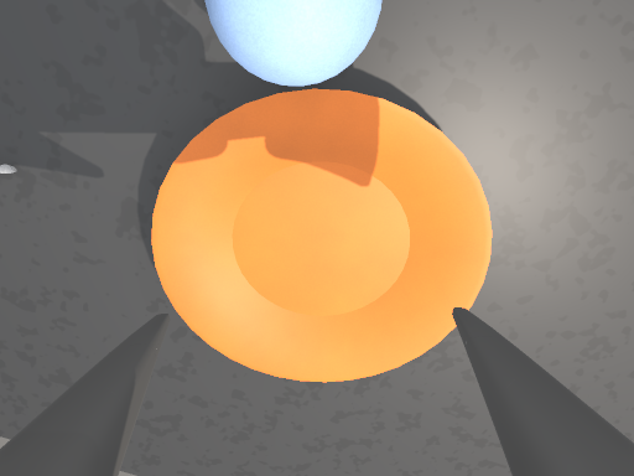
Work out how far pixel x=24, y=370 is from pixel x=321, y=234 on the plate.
~202mm
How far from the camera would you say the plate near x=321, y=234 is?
Maybe 216mm.
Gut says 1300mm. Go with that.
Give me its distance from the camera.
216mm, roughly.
